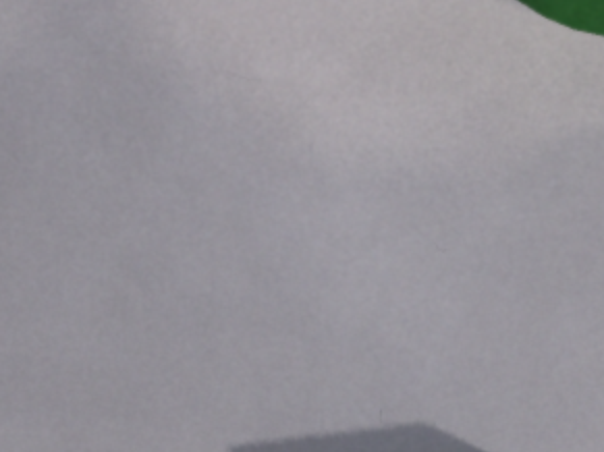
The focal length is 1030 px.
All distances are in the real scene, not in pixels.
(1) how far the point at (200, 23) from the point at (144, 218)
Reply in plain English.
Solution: The distance is about 0.042 metres.
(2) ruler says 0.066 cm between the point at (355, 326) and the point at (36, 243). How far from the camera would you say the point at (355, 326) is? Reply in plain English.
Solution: The point at (355, 326) sits about 0.216 metres away.
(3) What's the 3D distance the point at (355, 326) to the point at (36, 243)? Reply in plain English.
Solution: 0.066 cm can't be right. It looks like about 0.066 metres.
